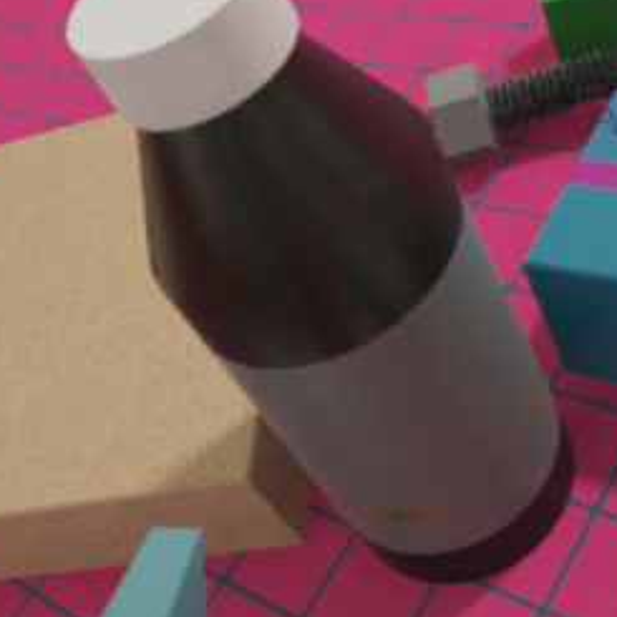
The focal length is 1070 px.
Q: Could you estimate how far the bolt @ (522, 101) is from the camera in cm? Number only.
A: 29.4
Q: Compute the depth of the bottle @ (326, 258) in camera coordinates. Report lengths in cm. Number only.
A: 16
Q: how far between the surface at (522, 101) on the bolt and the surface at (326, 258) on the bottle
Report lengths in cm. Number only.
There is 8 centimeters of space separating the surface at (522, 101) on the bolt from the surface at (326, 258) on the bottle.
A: 8
